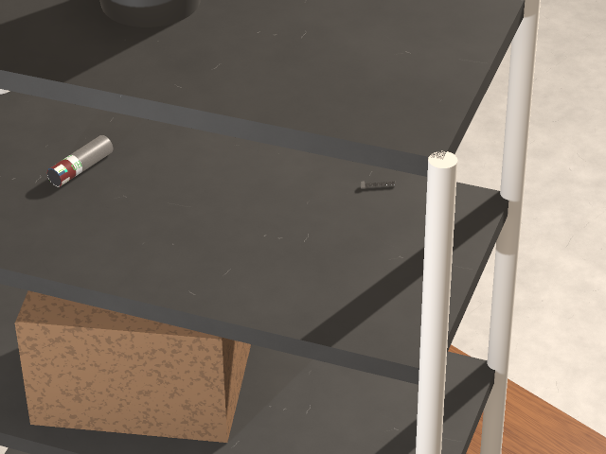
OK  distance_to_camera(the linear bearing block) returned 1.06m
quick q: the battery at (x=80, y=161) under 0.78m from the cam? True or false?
false
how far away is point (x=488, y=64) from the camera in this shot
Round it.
around 0.99m
